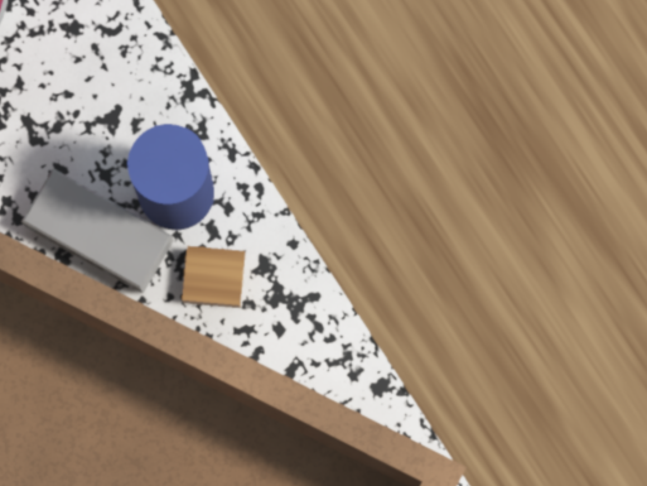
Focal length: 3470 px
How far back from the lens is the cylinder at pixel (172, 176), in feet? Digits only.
4.3
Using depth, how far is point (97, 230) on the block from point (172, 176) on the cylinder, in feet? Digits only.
0.2
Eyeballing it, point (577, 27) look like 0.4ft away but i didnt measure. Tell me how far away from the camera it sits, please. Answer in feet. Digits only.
7.1
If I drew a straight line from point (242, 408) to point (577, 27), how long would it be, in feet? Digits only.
2.7
